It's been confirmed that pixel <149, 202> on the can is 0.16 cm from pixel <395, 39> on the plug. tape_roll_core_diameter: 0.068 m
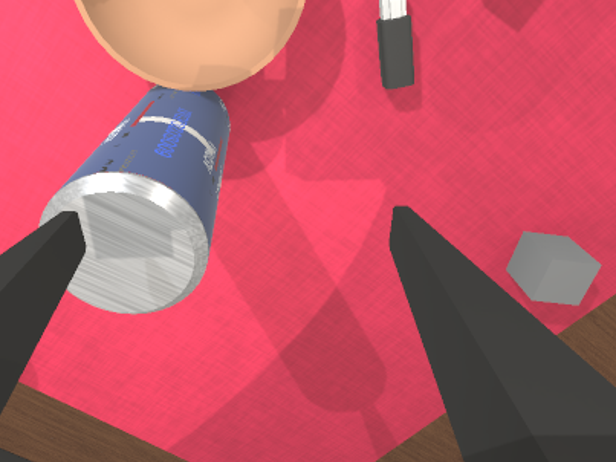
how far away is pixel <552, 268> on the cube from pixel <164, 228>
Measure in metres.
0.249 m.

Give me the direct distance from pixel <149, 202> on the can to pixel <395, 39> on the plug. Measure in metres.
Roughly 0.16 m. The 0.16 cm figure must have the wrong number or unit.

